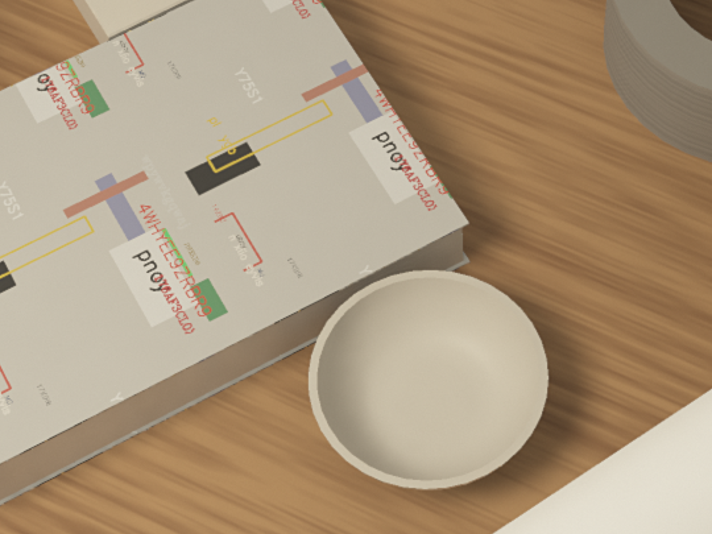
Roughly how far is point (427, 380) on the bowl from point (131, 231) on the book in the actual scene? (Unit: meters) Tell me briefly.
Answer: About 0.12m, straight-line.
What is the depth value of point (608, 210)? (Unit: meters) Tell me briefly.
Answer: 0.743m or so.
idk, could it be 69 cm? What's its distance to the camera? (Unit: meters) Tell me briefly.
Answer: The depth is 0.743m.
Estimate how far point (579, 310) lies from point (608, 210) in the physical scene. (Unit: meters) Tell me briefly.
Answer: My estimate is 0.044m.
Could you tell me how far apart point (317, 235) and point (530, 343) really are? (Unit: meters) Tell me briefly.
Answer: Roughly 0.087m in a straight line.
